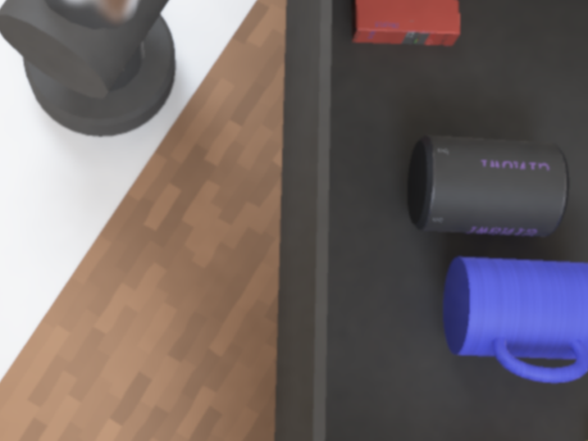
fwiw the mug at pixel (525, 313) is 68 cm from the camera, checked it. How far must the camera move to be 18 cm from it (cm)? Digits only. 50
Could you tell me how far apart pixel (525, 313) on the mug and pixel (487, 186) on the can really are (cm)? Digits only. 9.5
